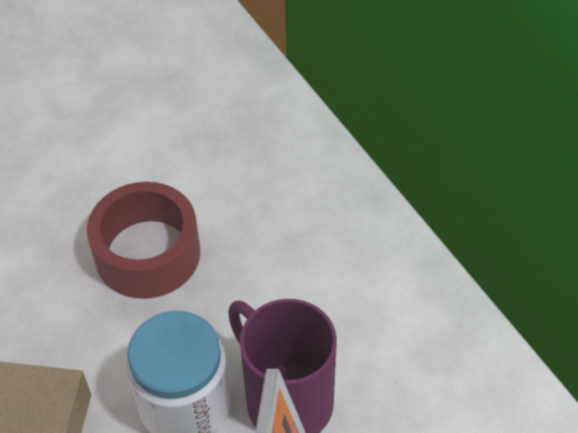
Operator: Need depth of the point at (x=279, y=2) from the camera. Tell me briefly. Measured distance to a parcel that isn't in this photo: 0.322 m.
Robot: Estimated at 2.199 m.
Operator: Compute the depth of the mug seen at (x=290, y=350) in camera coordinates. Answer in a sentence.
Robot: The depth is 0.886 m.
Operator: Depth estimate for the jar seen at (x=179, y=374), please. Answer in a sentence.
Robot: It's roughly 0.797 m from the lens.
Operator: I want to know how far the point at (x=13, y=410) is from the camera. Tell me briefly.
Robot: About 0.838 m from the camera.
